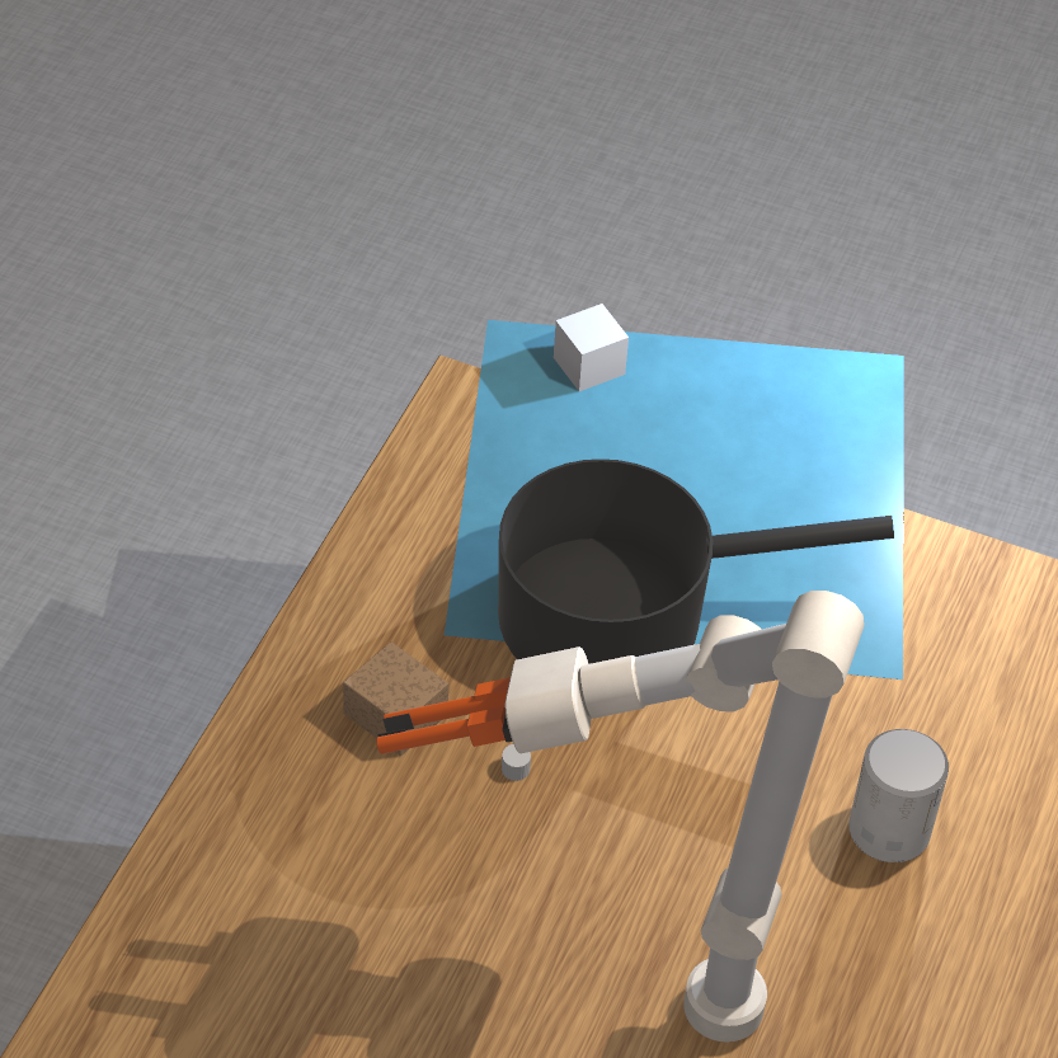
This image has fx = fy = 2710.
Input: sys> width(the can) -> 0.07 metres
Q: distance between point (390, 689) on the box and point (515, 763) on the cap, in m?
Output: 0.13 metres.
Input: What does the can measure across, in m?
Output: 0.07 metres.
